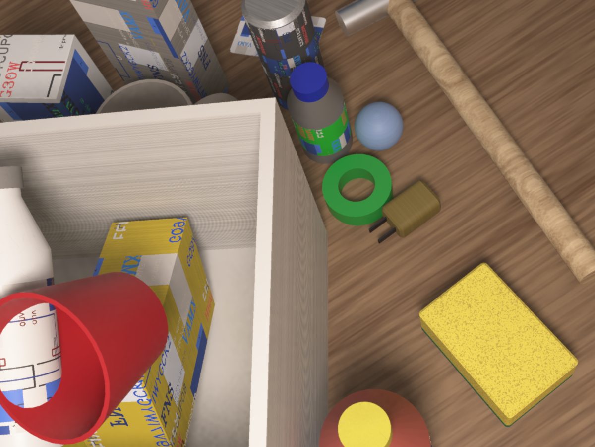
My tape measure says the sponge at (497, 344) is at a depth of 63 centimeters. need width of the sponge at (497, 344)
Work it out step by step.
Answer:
Depth ≈ 63.0 cm (your figure)
Opposite edges: (460, 374), (532, 312)
Size in the image = √((532 − 460)² + (374 − 312)²) = 95 px
Focal length ≈ 830 px
Real size = depth × size in the image / focal length = 63.0 × 95 / 830 = 7.2 cm
